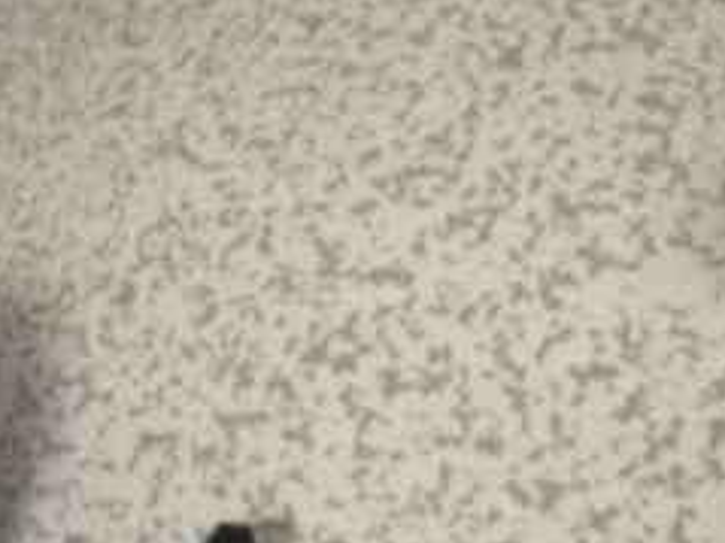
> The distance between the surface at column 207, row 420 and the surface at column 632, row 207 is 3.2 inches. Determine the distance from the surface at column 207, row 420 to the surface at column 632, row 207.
3.2 inches, going by the figure you gave.
